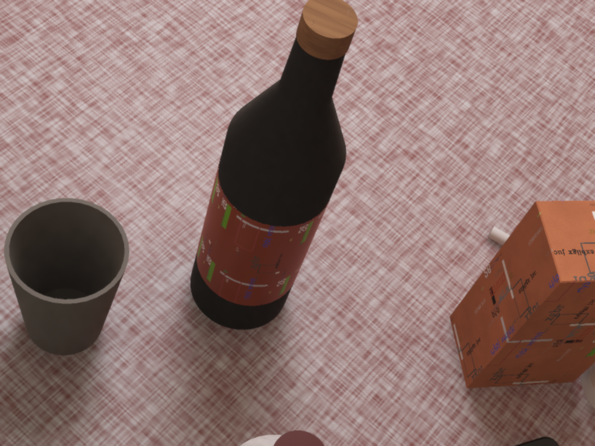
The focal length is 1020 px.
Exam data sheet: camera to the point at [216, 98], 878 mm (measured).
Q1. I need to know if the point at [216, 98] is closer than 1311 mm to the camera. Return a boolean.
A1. True

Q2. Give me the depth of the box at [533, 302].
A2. Depth: 673 mm.

